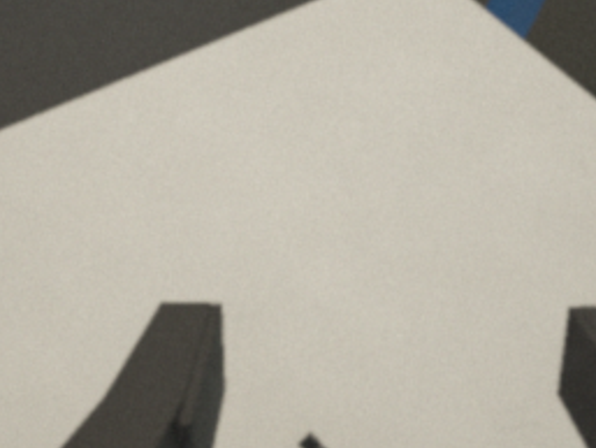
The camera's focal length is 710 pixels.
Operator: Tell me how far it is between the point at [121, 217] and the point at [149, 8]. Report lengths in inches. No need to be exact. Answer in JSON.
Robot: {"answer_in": 60}
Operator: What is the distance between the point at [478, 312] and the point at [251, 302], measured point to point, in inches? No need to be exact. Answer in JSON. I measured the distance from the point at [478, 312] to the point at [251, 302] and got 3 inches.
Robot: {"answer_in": 3}
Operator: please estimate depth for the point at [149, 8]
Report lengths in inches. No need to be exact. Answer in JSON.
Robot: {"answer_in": 63}
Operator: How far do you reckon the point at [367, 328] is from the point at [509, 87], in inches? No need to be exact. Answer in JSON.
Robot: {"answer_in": 5}
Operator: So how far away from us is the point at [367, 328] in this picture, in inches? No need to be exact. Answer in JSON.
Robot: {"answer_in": 9}
